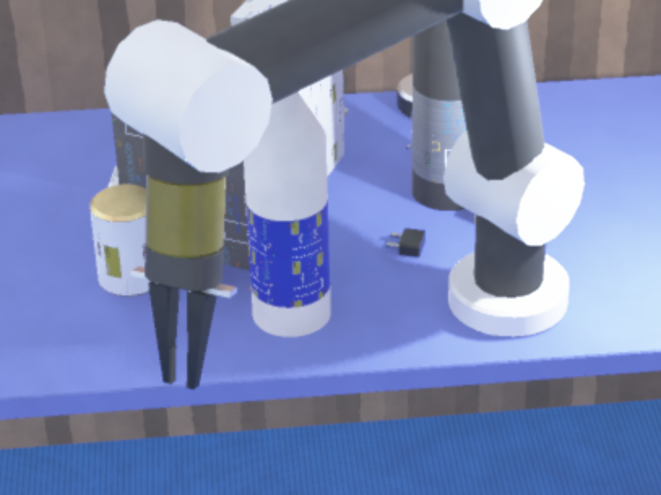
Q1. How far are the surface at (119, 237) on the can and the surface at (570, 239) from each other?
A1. About 1.8 feet

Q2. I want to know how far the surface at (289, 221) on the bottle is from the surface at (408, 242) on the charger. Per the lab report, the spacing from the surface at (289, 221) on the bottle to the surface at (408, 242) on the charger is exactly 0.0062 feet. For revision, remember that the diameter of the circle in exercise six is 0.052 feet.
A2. I think there's been a mix-up: it looks like 0.8 feet, not 0.0062 feet.

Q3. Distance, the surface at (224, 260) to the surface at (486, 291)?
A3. About 1 foot

